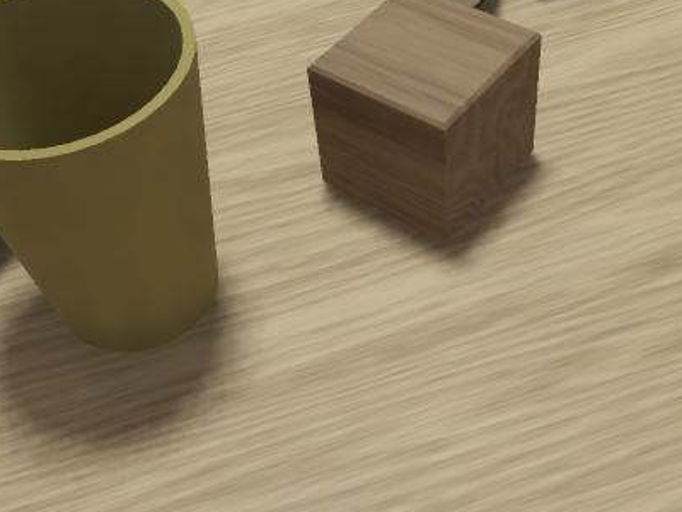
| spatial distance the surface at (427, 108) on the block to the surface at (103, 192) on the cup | 0.091 m |
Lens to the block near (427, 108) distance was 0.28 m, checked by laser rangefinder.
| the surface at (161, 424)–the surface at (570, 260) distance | 0.126 m |
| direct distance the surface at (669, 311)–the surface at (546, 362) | 0.039 m |
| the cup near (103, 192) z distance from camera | 0.238 m |
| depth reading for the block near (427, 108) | 0.28 m |
